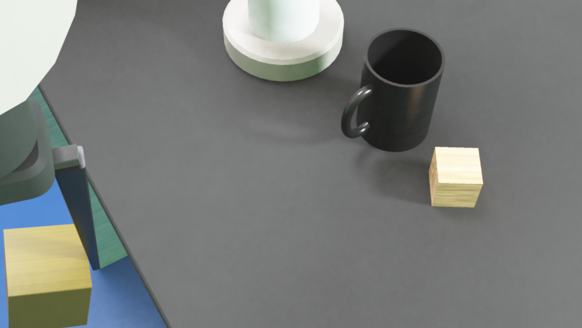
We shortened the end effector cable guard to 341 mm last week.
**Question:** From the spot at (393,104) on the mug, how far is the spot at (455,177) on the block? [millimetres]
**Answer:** 93 mm

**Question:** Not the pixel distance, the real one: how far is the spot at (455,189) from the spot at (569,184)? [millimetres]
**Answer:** 134 mm

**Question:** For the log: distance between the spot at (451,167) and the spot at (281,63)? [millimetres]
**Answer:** 222 mm

